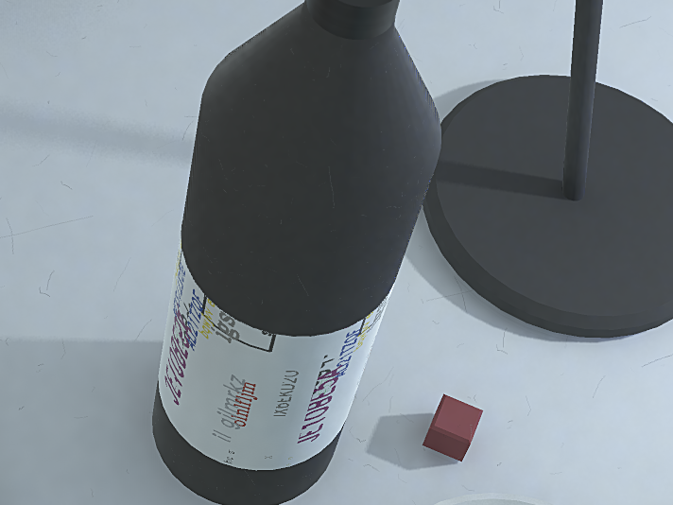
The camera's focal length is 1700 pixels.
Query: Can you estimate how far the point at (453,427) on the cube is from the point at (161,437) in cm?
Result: 13.6
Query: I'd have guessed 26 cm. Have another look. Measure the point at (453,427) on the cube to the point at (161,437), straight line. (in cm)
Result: 13.6
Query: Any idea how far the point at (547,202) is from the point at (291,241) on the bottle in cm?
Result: 31
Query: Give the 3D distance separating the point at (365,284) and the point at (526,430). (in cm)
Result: 22.1
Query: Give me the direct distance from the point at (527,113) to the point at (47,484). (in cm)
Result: 32.7
